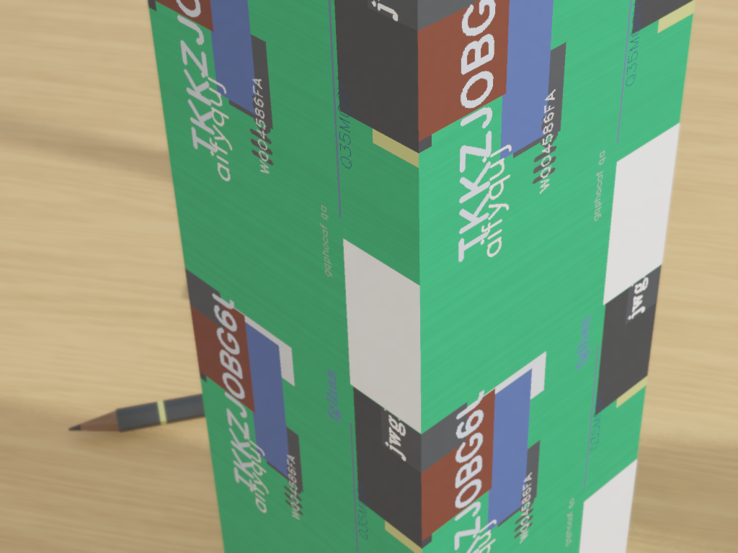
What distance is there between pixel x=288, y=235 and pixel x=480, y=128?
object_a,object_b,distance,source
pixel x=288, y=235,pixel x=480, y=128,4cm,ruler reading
4cm

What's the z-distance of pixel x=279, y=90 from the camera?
19.6cm

